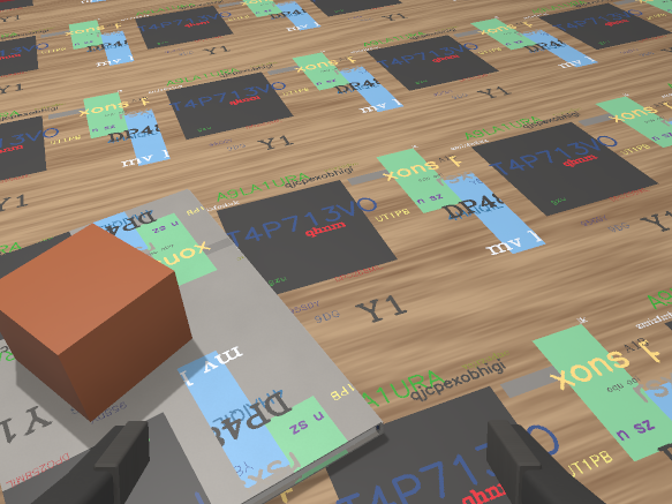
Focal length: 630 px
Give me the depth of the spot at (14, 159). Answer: ~0.462 meters
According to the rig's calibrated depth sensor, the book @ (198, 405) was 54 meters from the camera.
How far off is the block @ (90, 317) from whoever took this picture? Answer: ~0.26 meters
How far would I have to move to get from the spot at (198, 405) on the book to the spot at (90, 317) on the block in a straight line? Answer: ~0.061 meters
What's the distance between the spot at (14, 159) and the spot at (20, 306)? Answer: ~0.24 meters
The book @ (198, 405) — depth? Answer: About 0.279 meters, going by the photo. Is 54 meters a typo?
